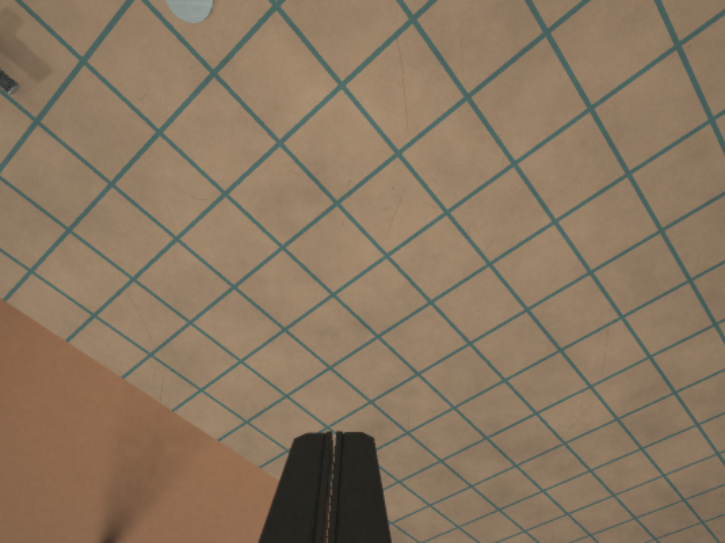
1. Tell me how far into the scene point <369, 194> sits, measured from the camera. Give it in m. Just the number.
0.299
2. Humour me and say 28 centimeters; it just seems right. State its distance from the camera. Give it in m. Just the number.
0.299
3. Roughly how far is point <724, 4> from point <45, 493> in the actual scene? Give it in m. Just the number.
2.213
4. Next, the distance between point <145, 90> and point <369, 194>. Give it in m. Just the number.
0.139
